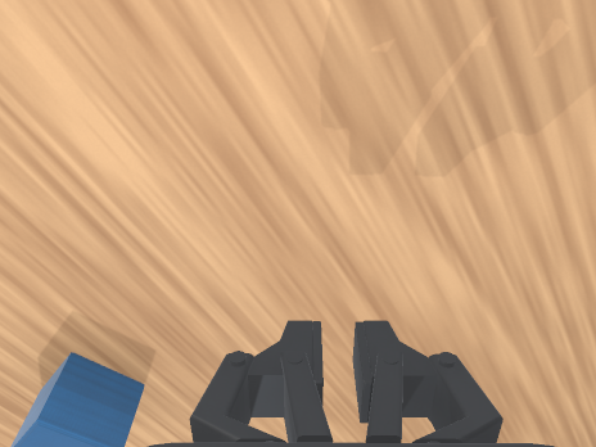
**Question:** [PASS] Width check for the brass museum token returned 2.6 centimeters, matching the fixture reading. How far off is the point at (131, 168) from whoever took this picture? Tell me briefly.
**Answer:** Approximately 17.2 centimeters.

